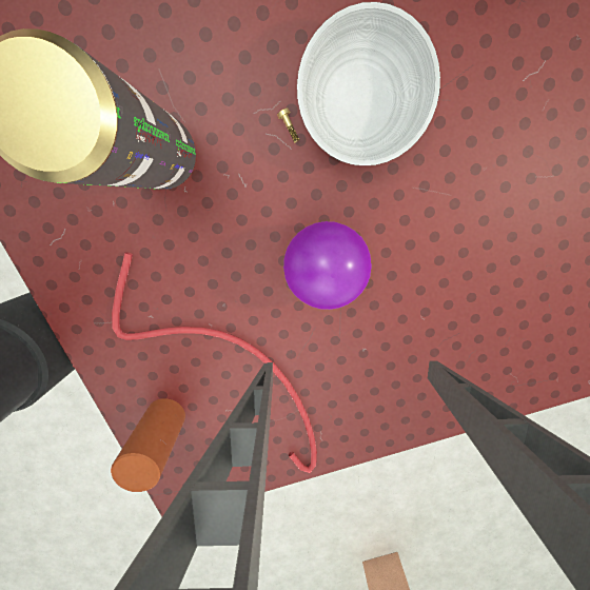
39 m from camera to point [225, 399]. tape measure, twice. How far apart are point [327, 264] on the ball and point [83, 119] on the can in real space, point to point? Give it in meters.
I get 0.144 m.

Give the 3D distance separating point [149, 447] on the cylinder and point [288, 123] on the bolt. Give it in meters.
Somewhere around 0.263 m.

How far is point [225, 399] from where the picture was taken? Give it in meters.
39 m can't be right. It looks like about 0.315 m.

